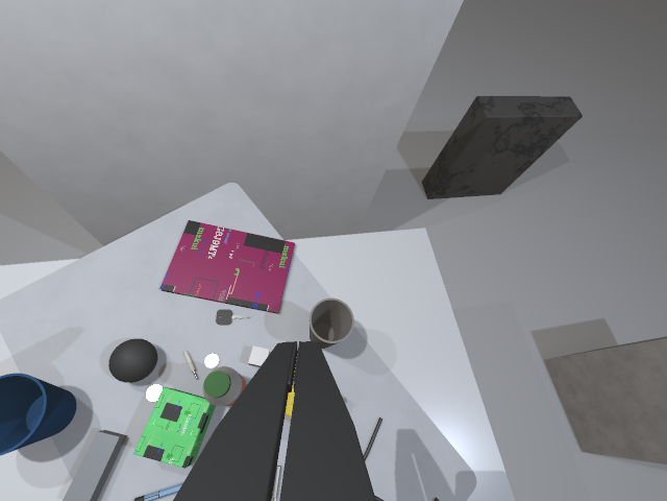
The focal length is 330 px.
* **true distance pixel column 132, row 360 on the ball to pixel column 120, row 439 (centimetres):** 11
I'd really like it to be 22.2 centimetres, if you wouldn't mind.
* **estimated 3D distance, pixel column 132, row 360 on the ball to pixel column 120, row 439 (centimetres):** 11
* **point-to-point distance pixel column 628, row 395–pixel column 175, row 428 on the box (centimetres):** 134.3
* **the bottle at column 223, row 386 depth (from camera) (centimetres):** 39.5
